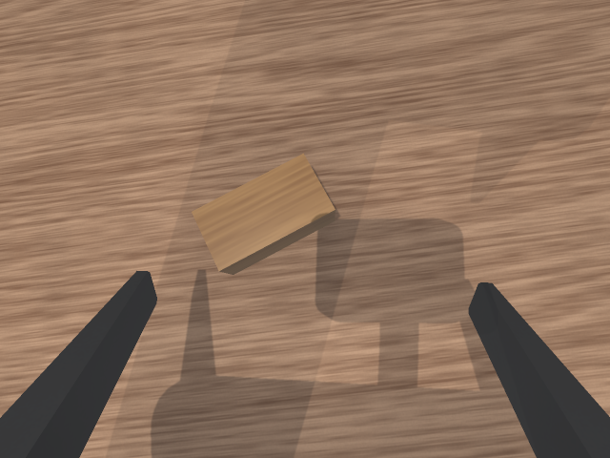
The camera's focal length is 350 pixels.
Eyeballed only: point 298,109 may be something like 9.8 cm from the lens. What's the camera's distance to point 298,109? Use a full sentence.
Measured from the camera, point 298,109 is 17 cm away.
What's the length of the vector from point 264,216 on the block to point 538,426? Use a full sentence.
The straight-line distance between point 264,216 on the block and point 538,426 is 10.5 cm.
